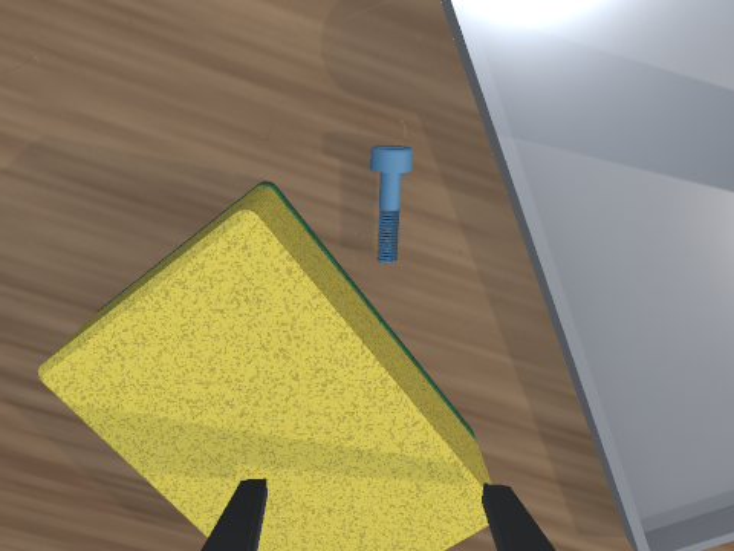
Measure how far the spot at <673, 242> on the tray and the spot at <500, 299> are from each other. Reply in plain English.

A straight line from the spot at <673, 242> on the tray to the spot at <500, 299> would be 5.1 centimeters long.

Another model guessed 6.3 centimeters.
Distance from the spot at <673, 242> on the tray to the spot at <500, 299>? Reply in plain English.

A straight line from the spot at <673, 242> on the tray to the spot at <500, 299> would be 5.1 centimeters long.

